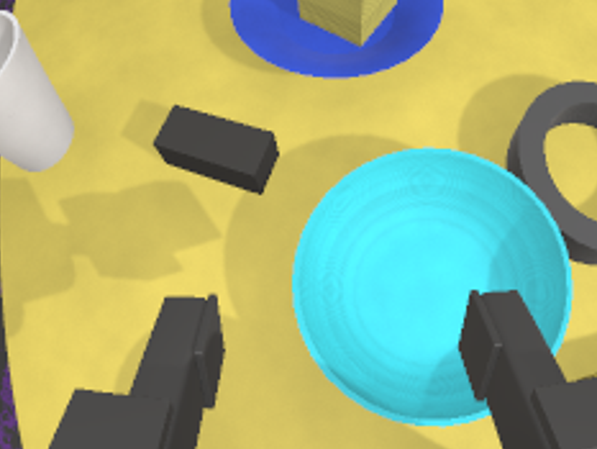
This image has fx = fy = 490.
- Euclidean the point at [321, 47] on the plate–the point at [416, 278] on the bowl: 0.16 meters.
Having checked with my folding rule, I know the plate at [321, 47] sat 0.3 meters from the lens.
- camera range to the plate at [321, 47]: 0.3 meters.
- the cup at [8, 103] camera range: 0.22 meters.
